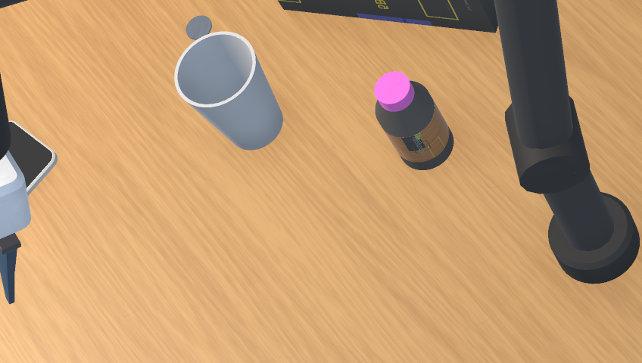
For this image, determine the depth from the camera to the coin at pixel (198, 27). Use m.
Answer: 1.88 metres
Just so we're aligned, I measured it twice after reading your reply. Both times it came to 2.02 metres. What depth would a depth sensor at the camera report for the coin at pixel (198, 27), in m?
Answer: 2.02 metres
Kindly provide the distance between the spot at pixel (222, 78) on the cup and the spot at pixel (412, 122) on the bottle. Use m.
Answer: 0.22 metres
